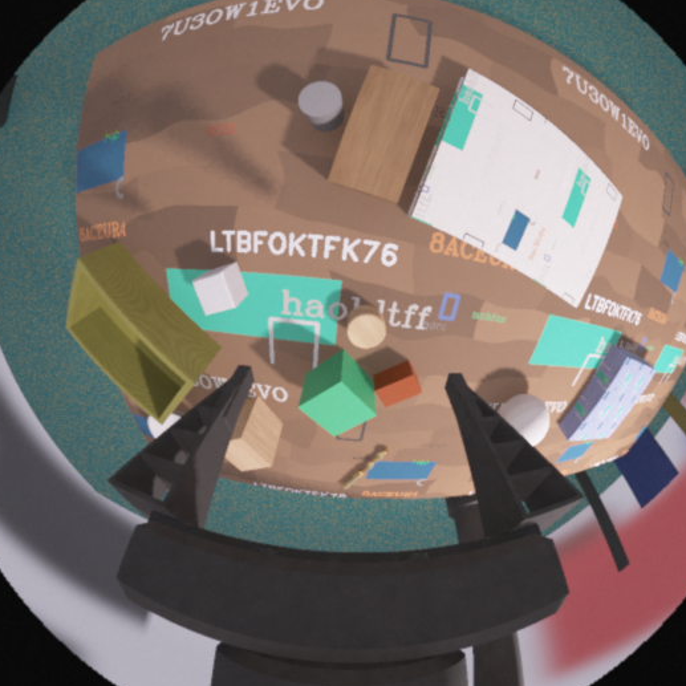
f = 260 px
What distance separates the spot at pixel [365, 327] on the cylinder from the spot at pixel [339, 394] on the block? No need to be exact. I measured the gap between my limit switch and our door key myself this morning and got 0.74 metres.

~0.06 metres

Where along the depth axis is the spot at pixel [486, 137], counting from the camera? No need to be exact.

Depth: 0.13 metres.

